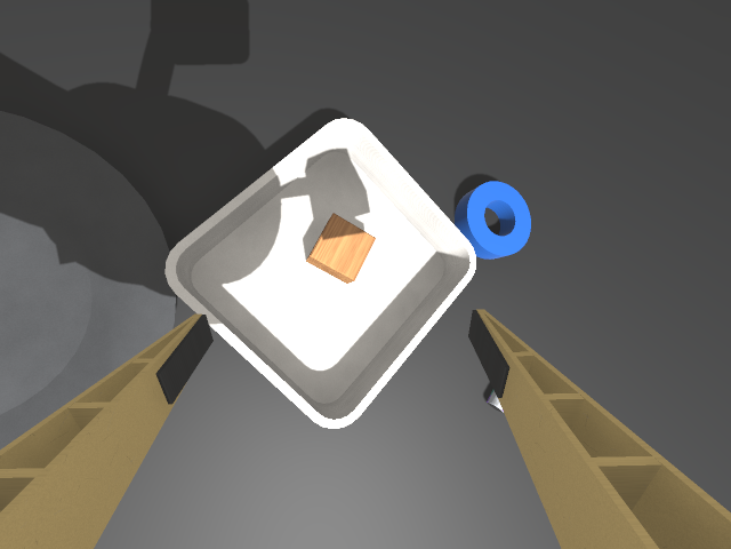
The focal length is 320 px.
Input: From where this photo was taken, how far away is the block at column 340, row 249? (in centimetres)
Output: 22.1 centimeters.
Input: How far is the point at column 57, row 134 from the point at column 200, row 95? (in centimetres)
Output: 9 centimeters.
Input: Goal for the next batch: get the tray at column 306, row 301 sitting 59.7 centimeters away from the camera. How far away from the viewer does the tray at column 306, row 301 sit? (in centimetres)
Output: 23.4 centimeters.
